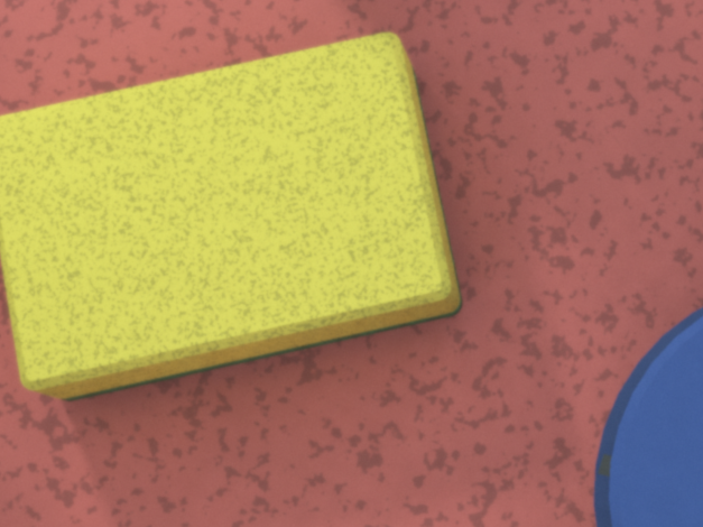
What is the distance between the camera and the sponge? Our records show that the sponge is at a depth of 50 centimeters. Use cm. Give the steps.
Depth ≈ 50.0 cm, as given
No estimate is needed, so the answer is 50.0 cm.
